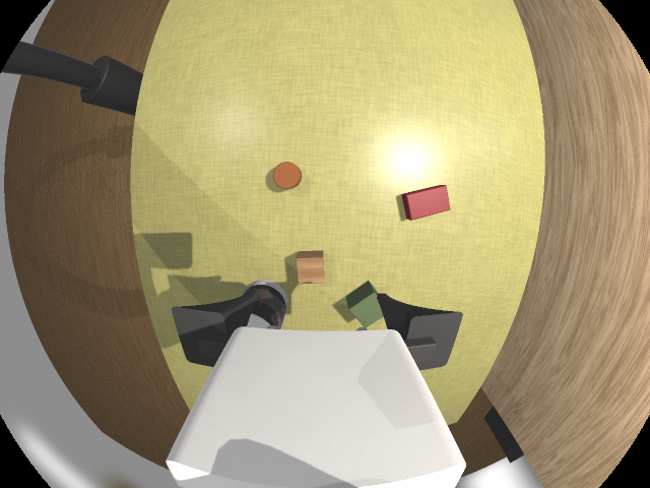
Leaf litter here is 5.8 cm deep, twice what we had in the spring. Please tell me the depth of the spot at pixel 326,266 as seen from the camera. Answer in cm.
26.4
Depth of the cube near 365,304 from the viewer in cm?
23.9
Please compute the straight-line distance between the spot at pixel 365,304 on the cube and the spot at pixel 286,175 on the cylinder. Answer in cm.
15.8
